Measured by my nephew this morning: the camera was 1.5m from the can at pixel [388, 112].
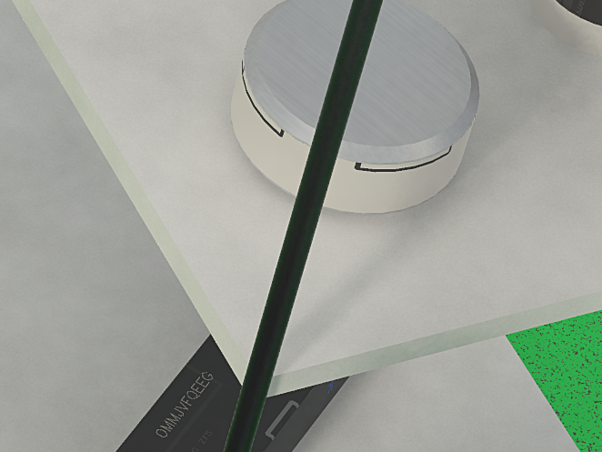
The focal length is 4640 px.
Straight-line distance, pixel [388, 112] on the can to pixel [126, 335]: 0.29m.
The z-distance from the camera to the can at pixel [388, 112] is 1.5m.
